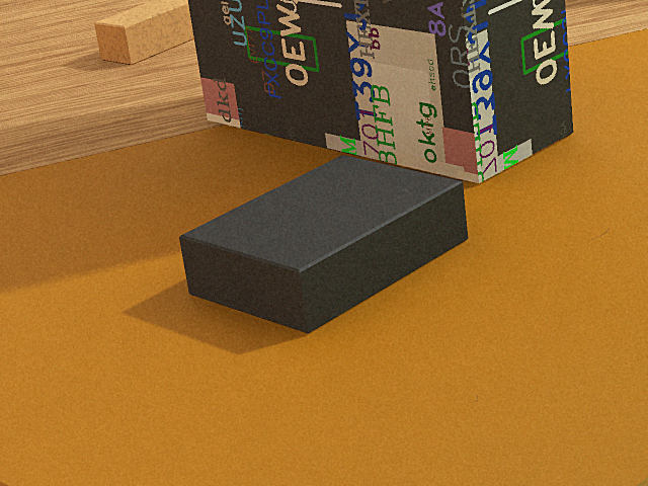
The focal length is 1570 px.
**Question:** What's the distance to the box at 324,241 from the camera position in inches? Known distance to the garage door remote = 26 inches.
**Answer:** 20.9

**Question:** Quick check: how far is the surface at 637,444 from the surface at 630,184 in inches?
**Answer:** 7.4

